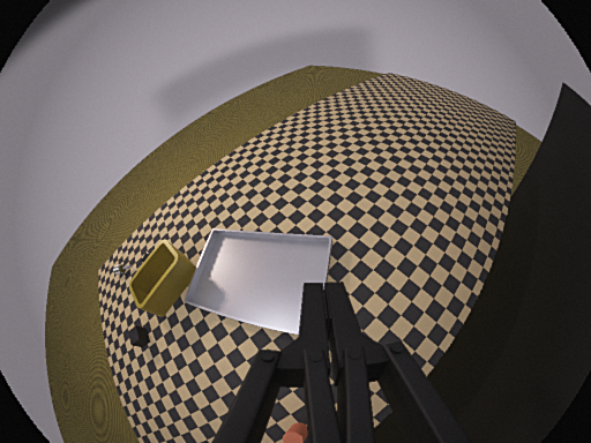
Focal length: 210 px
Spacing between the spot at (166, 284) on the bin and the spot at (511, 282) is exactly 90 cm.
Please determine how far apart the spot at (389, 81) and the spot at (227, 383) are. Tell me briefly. It comes to 128 cm.
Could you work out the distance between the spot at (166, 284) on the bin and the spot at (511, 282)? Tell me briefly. It comes to 90 cm.
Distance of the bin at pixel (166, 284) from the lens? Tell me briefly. It's 34 cm away.
